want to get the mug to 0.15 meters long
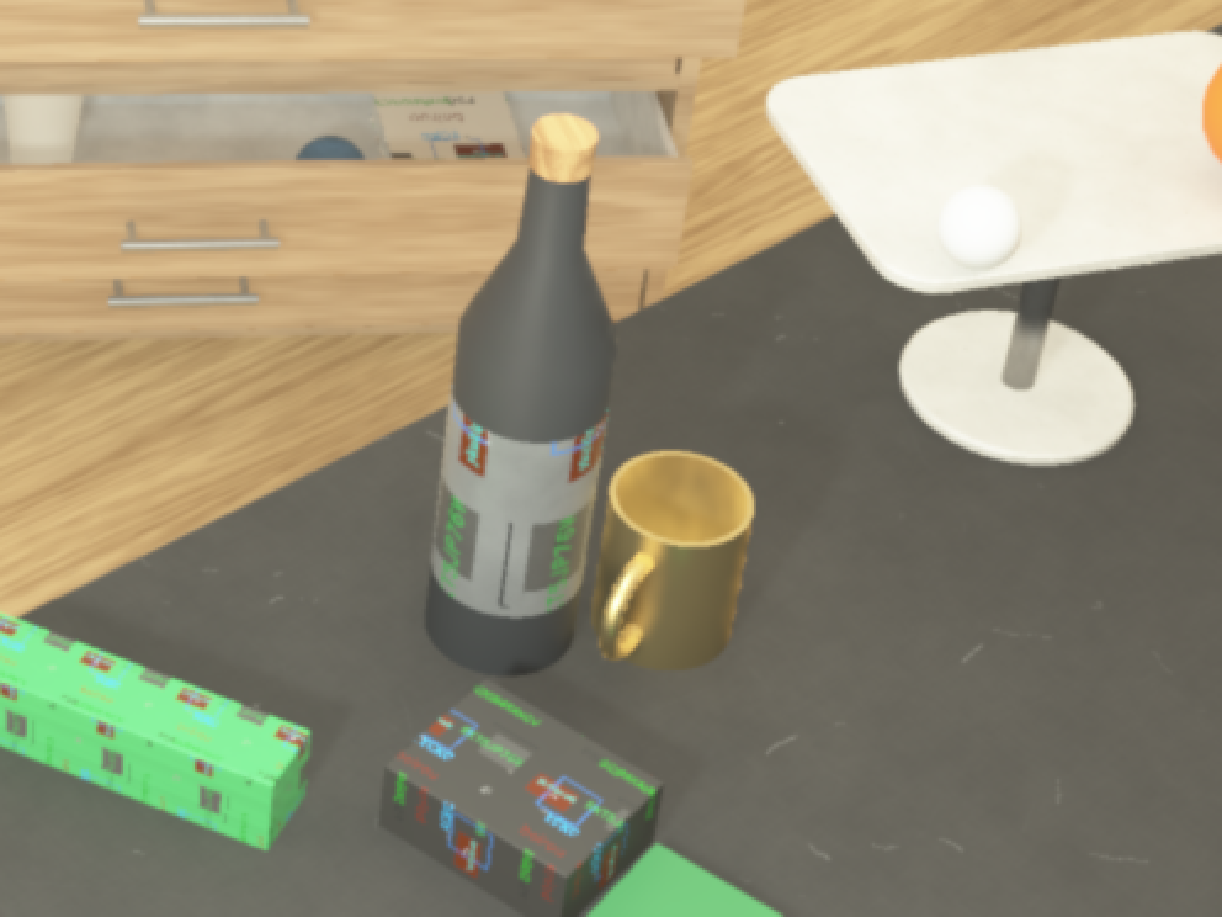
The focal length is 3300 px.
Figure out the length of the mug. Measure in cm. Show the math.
Distance: about 165.5 cm
Edges: (650, 666), (690, 455)
Span in pixels = sqrt((690 - 650)^2 + (666 - 455)^2) = 215 px
Physical span = distance * span in pixels / focal length = 165.5 * 215 / 3300 = 10.8 cm
